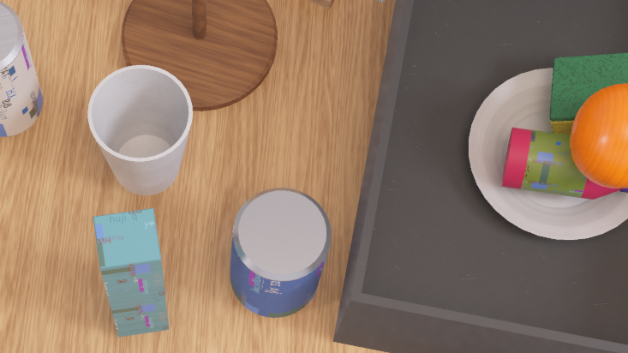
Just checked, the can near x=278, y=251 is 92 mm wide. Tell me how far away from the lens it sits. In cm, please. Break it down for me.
Actual span = 9.2 cm (given)
Edges: (232, 239), (323, 265)
Apparent span = sqrt((323 - 232)**2 + (265 - 239)**2) = 95 px
Focal length ~ 1190 px
Distance = focal length * actual span / apparent span = 1190 * 9.2 / 95 = 115.2 cm
